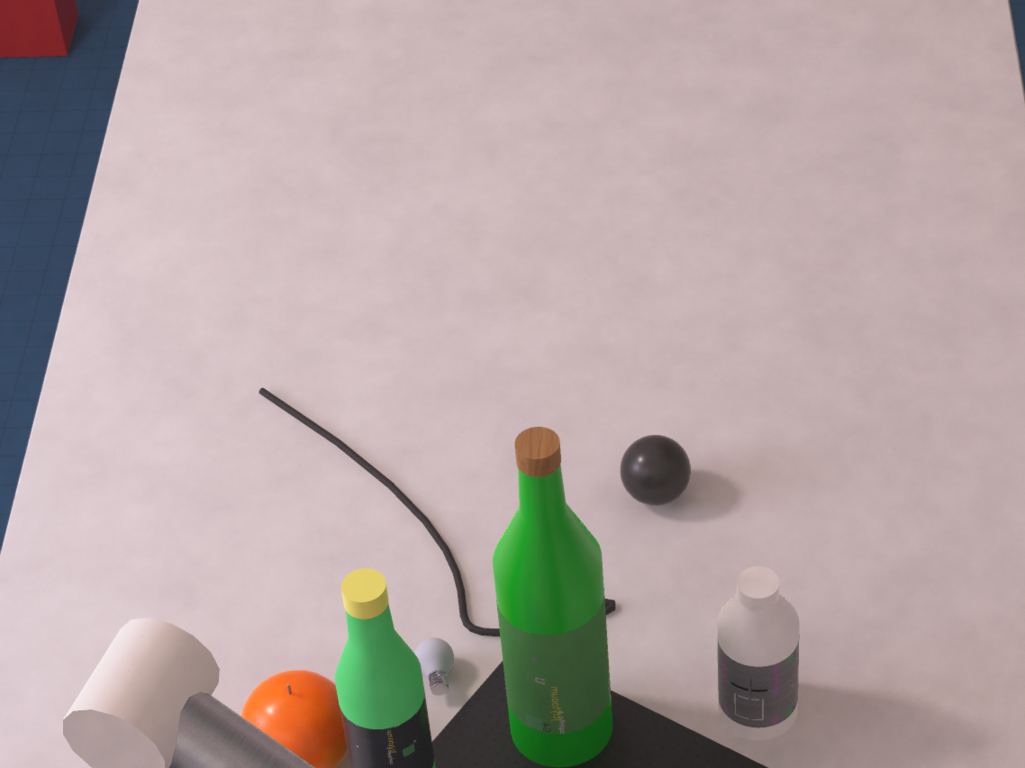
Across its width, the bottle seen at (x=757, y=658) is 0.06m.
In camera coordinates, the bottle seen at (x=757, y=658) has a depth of 1.88m.
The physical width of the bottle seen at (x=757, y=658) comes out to 0.06m.
